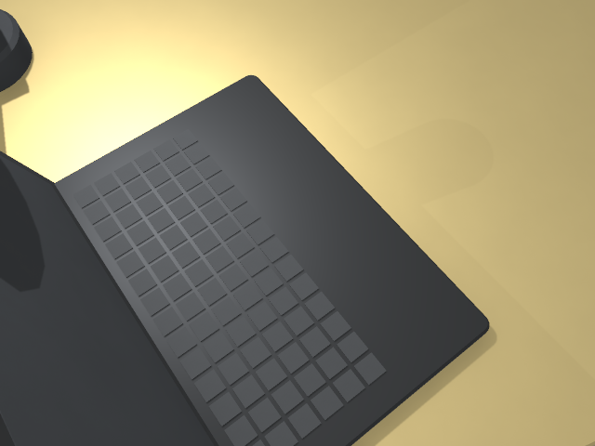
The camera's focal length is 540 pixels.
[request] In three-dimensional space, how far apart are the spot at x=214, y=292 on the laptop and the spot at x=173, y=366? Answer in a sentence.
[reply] Taking depth into account, the spot at x=214, y=292 on the laptop and the spot at x=173, y=366 are 6 cm apart.
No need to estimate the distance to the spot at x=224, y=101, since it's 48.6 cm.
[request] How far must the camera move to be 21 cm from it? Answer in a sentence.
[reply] It works out to 27.6 cm.
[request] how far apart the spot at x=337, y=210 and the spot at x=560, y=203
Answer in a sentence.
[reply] The distance from the spot at x=337, y=210 to the spot at x=560, y=203 is 18.6 cm.
